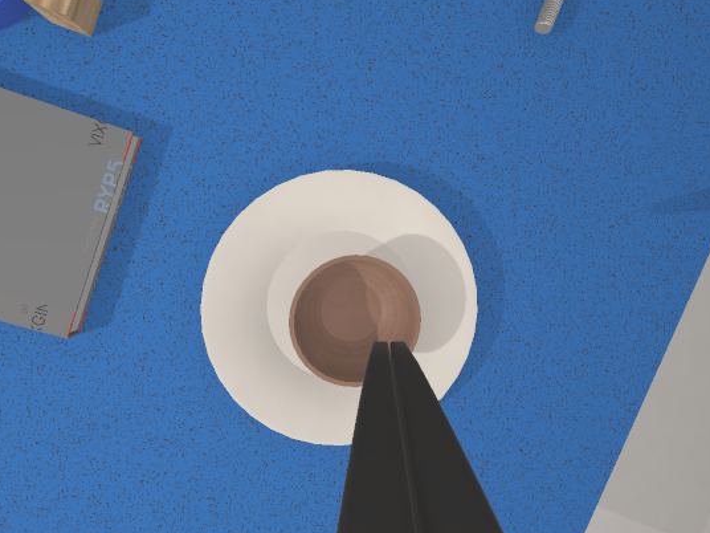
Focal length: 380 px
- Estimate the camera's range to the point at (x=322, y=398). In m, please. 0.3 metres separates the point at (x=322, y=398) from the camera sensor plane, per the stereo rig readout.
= 0.3
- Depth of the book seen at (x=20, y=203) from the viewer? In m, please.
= 0.26
